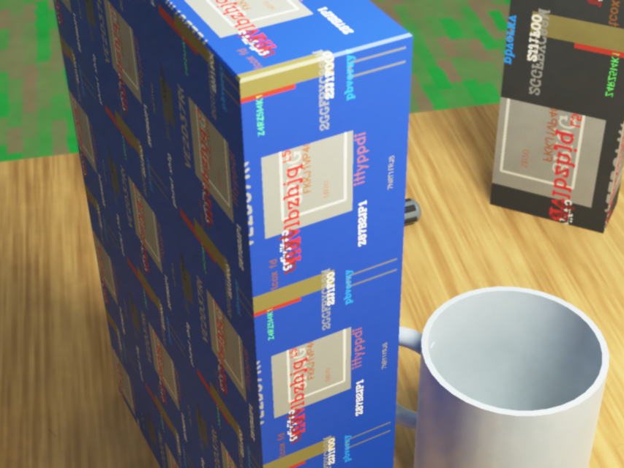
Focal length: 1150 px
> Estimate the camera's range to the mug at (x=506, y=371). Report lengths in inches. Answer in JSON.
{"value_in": 24.6}
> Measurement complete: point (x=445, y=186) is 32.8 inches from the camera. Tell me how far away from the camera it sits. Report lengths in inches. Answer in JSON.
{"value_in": 32.8}
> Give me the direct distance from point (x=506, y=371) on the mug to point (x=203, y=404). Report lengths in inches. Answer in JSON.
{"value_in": 8}
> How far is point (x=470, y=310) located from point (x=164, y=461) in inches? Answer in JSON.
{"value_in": 7.1}
